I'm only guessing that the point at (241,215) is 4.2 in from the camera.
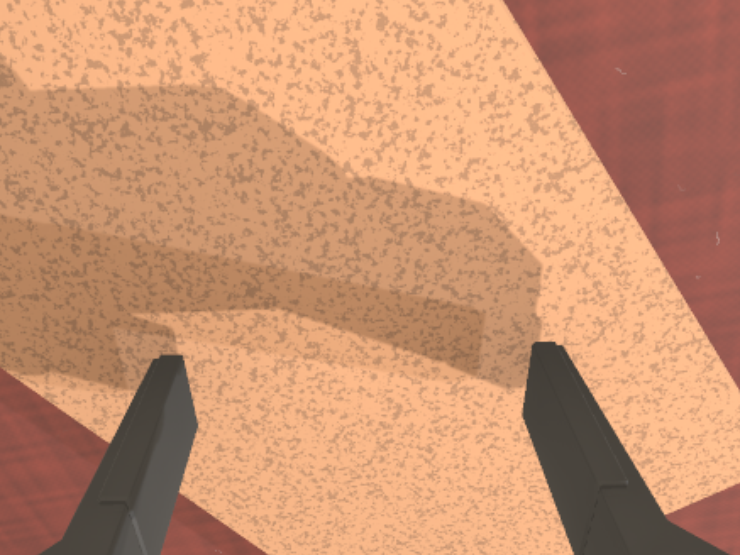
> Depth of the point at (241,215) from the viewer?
5.2 in
